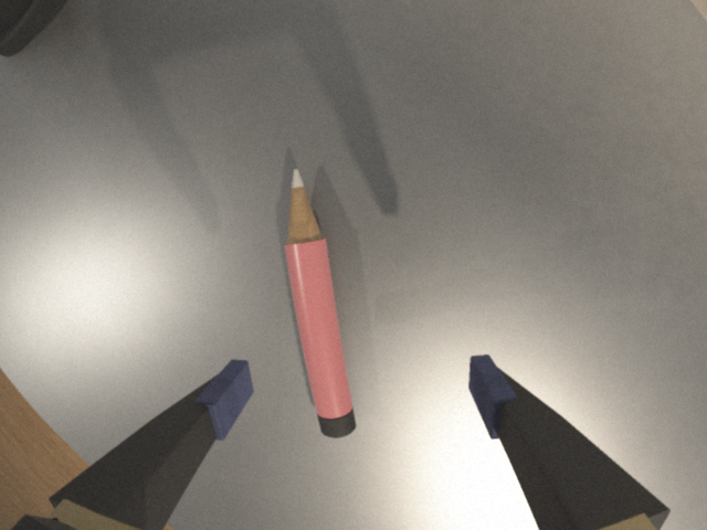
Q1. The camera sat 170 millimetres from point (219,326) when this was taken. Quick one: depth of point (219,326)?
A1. 170 millimetres

